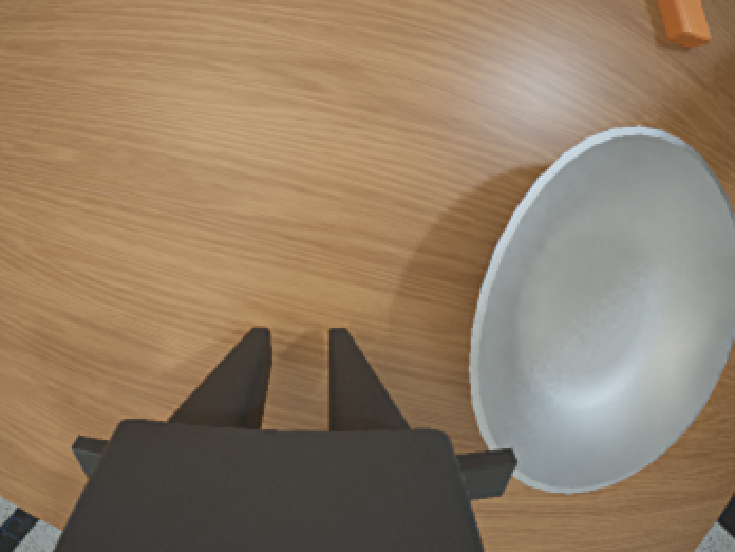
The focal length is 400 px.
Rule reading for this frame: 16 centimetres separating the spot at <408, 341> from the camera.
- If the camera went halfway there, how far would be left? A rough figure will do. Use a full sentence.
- It works out to 8 centimetres.
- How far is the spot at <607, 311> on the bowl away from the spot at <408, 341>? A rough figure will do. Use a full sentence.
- The Euclidean distance from the spot at <607, 311> on the bowl to the spot at <408, 341> measures 9 centimetres.
